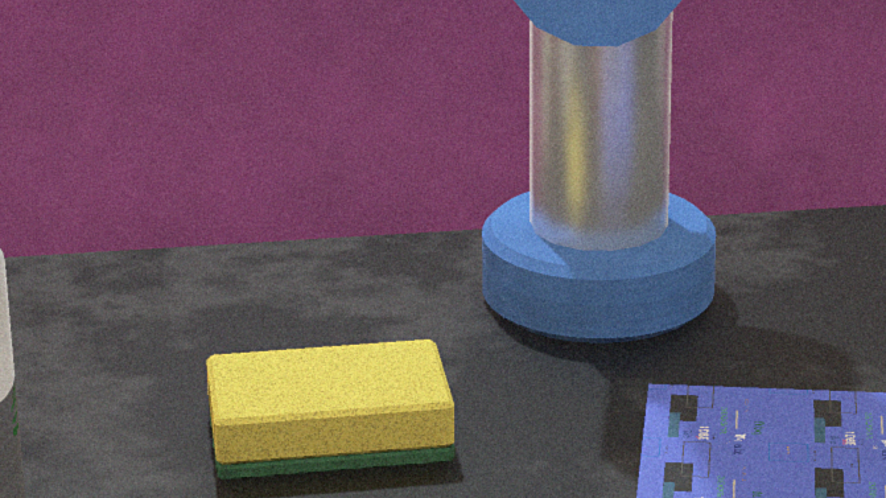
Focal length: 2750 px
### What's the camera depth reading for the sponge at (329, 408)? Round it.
about 105 cm

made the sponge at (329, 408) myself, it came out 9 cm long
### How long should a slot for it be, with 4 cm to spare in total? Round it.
13 cm

